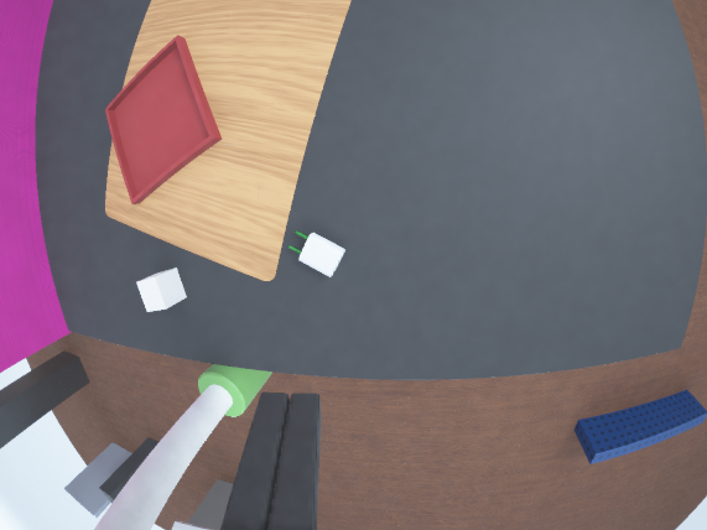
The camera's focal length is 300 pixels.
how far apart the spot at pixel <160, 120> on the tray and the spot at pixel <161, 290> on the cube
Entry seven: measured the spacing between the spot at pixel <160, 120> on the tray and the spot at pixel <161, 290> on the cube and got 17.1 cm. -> 17.1 cm.
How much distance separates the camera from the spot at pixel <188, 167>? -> 24.7 cm.
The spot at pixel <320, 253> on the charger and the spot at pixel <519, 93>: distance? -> 20.2 cm.
